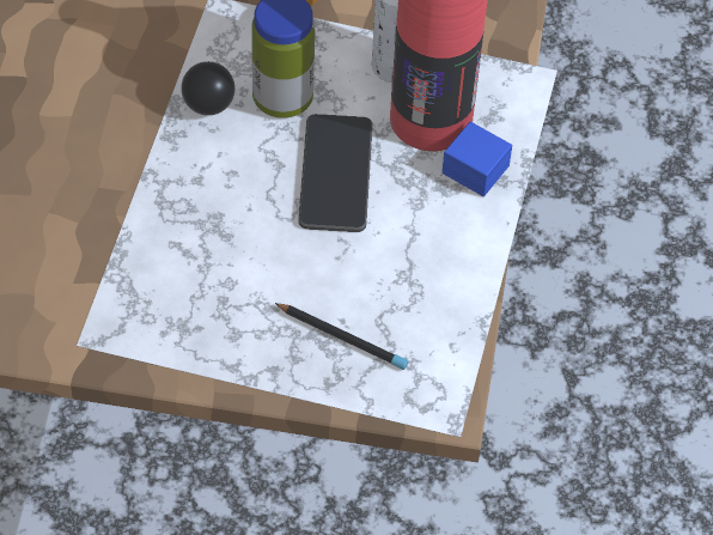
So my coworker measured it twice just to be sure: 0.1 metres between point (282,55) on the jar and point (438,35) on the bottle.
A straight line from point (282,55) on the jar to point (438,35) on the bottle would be 0.1 metres long.
